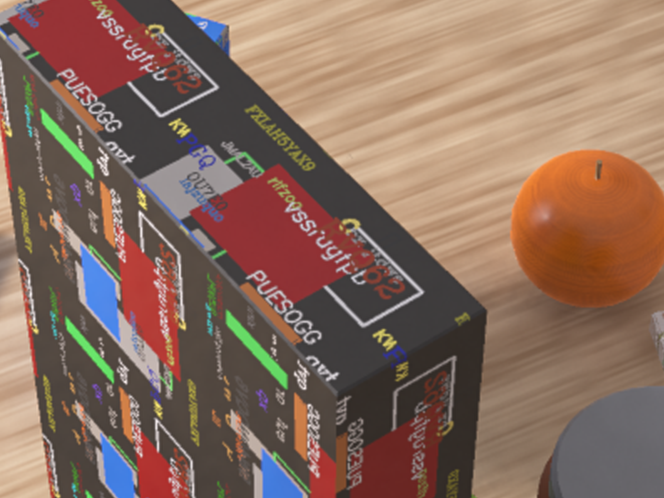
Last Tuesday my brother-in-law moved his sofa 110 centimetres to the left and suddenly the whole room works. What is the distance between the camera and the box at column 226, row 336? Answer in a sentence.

The depth at the box at column 226, row 336 is 69.9 centimetres.

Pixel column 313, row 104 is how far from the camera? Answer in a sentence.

In camera coordinates, pixel column 313, row 104 has a depth of 113.8 centimetres.

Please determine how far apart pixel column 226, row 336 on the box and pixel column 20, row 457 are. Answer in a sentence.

From pixel column 226, row 336 on the box to pixel column 20, row 457 it is 32.2 centimetres.

